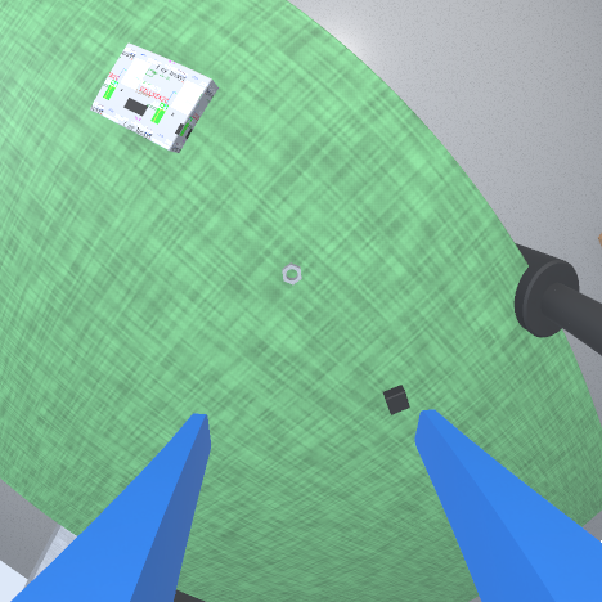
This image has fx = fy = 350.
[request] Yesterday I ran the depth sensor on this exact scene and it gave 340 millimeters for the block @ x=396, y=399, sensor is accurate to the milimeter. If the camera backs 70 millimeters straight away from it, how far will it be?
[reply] That comes to 410 millimeters.
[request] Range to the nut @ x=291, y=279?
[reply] 304 millimeters.
